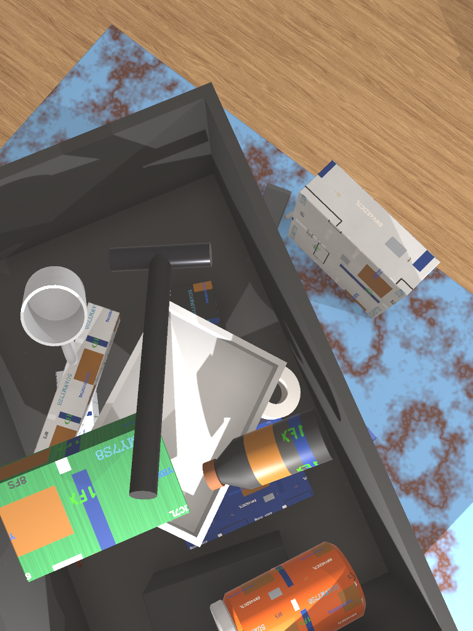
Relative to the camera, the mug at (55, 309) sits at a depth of 719 millimeters.
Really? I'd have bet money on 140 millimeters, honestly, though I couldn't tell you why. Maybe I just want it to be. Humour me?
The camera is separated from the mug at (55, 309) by 719 millimeters.
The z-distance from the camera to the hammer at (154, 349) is 624 millimeters.
